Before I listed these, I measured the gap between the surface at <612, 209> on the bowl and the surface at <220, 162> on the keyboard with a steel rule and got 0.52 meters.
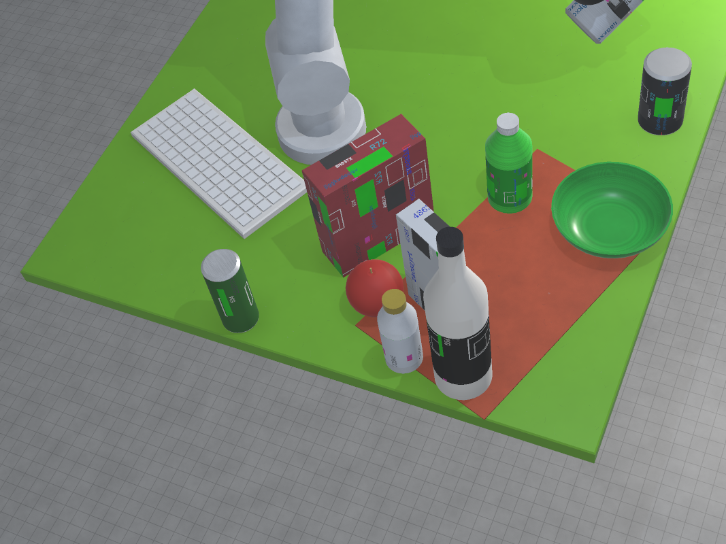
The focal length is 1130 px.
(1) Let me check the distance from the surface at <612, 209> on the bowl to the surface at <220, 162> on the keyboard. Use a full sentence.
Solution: The vector from the surface at <612, 209> on the bowl to the surface at <220, 162> on the keyboard has a length of 0.52 meters.
